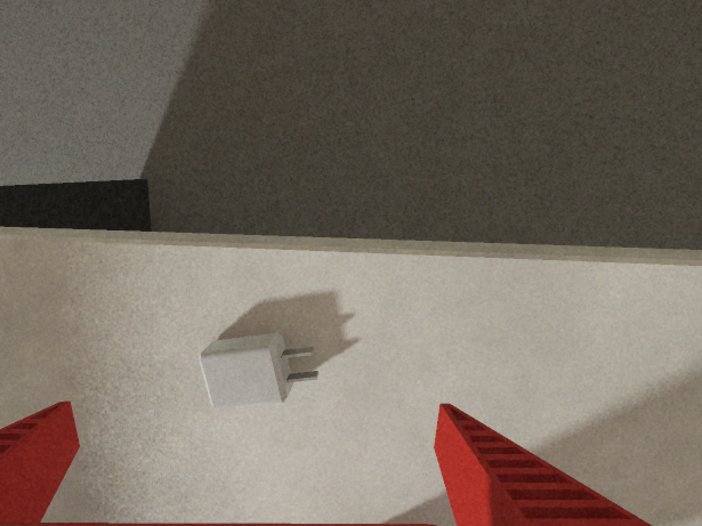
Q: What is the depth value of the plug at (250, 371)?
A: 19.5 centimeters
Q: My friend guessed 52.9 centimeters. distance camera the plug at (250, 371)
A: 19.5 centimeters
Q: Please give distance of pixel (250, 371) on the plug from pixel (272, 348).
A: 1.6 centimeters
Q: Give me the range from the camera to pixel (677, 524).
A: 21.4 centimeters
